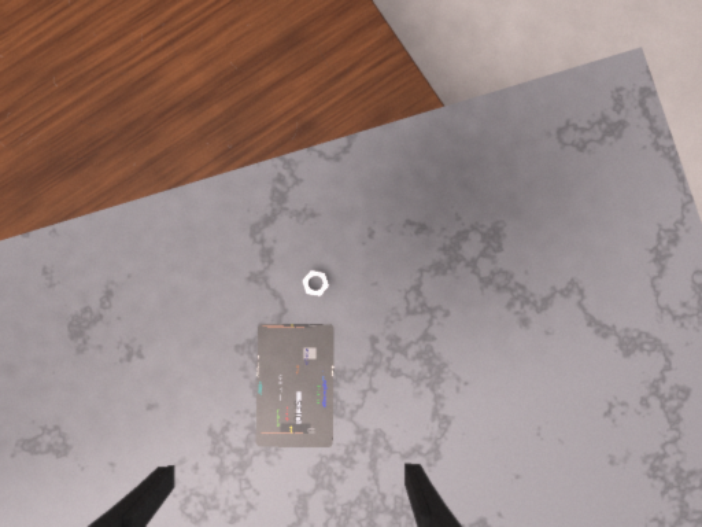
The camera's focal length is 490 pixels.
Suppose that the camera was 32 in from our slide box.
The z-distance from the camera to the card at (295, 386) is 13.7 in.
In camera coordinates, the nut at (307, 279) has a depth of 13.6 in.
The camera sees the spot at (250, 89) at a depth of 14.2 in.
